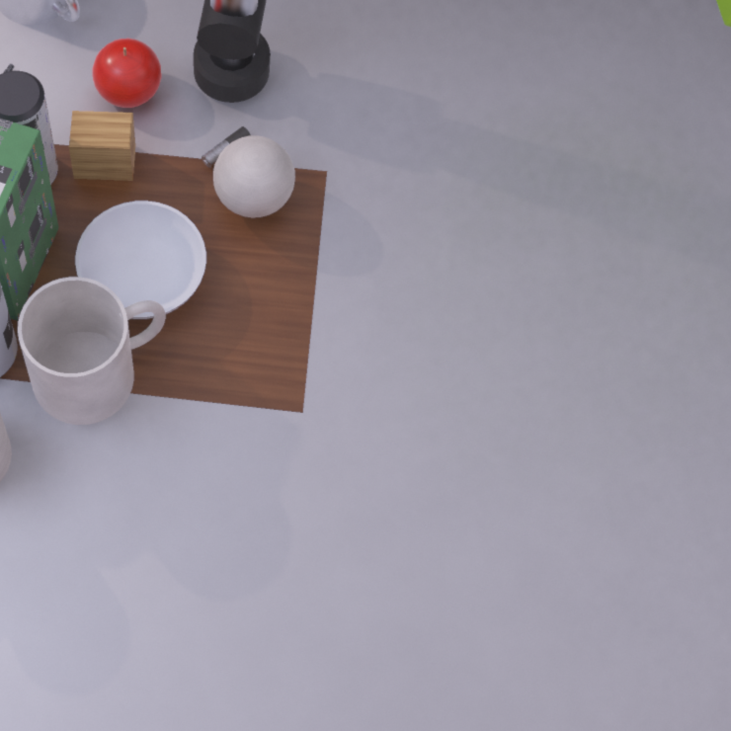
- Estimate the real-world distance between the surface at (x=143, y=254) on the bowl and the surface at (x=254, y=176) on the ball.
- 0.13m
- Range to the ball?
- 1.38m
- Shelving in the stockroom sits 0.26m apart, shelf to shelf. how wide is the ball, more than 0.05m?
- yes
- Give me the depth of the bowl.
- 1.42m
